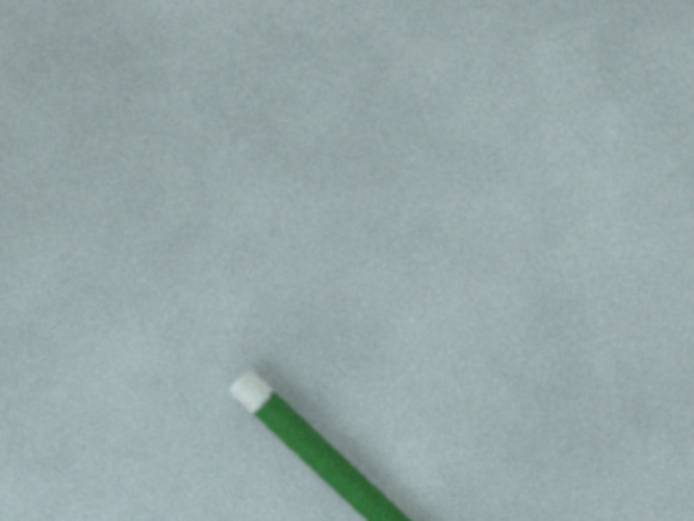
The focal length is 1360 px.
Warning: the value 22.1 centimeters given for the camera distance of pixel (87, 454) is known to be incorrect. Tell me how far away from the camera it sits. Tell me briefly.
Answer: Relative to the camera, pixel (87, 454) sits at a depth of 44.1 centimeters.
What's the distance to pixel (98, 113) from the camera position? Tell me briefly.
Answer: Relative to the camera, pixel (98, 113) sits at a depth of 43 centimeters.
